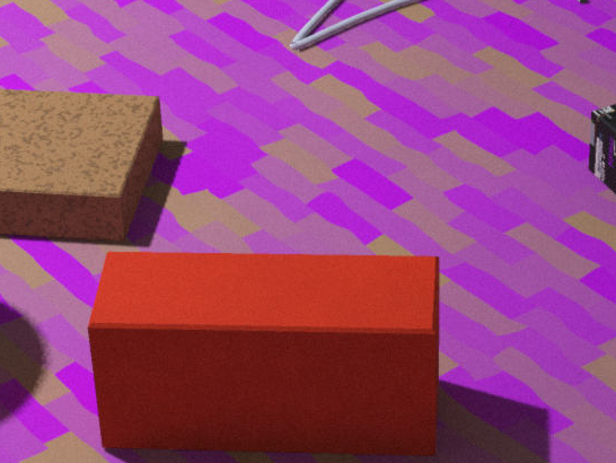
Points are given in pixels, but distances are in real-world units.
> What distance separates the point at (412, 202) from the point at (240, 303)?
6.4 inches
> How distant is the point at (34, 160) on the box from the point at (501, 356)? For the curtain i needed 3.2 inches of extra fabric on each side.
8.3 inches
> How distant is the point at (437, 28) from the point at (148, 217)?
7.5 inches
